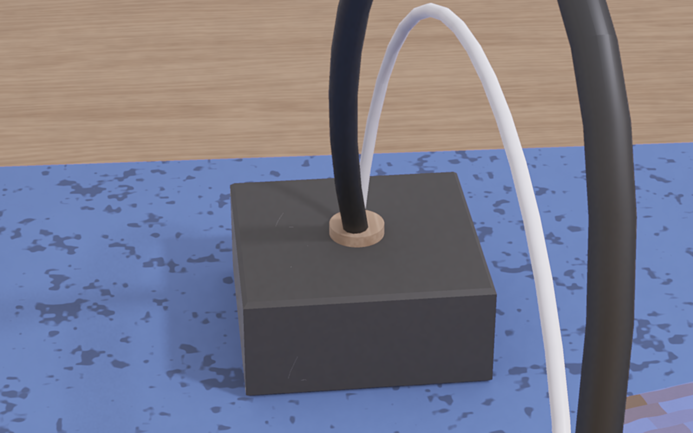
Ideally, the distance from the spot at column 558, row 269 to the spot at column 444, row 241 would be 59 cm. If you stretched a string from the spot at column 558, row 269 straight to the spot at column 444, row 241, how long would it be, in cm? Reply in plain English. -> It comes to 9.2 cm.
